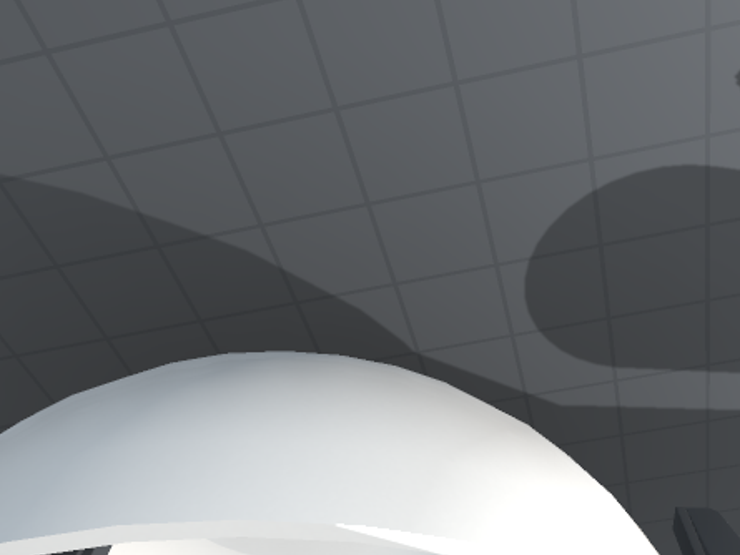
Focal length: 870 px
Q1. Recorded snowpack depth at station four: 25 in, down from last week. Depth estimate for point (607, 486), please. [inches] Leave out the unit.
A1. 7

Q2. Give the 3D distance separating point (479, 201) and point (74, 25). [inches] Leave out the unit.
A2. 2

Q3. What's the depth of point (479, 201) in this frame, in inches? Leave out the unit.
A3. 5

